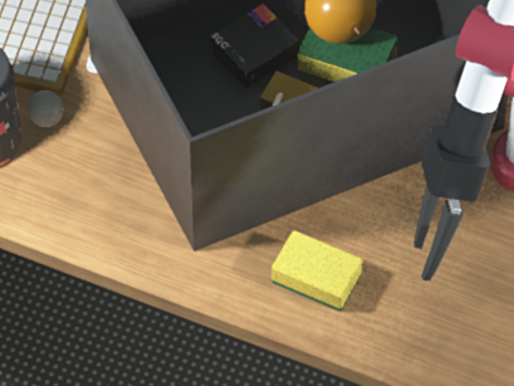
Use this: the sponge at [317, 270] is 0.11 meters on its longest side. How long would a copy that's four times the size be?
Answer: 0.44 meters.
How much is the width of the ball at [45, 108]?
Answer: About 0.05 meters.
